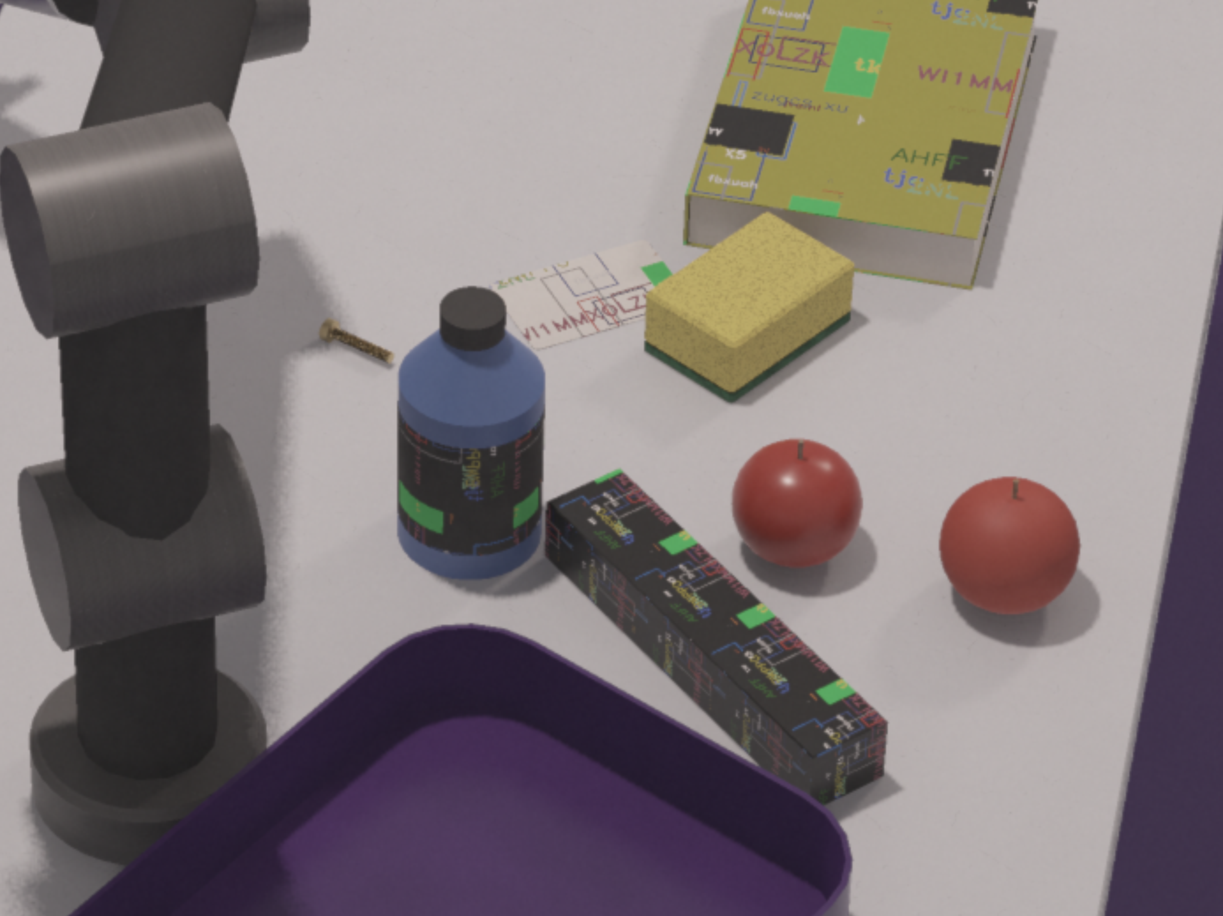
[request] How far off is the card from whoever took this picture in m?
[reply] 2.65 m
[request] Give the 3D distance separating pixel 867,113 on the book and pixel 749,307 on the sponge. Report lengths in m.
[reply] 0.17 m
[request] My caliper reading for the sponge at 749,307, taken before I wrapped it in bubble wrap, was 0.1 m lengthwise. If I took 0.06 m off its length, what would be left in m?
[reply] 0.04 m
